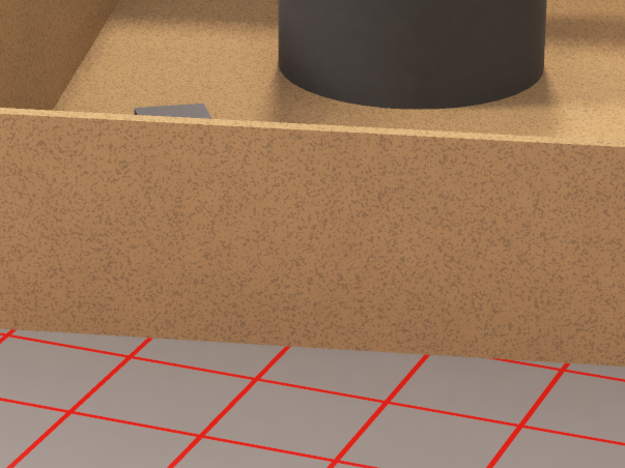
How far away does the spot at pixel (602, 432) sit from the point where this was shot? Around 35.5 inches
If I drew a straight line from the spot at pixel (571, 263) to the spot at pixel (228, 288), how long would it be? Around 4.4 inches
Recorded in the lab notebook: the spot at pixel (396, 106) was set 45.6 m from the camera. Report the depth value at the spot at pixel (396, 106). 45.6 m can't be right. It looks like about 45.6 inches.
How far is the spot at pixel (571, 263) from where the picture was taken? Around 36.8 inches
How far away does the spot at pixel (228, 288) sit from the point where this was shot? Around 37.5 inches
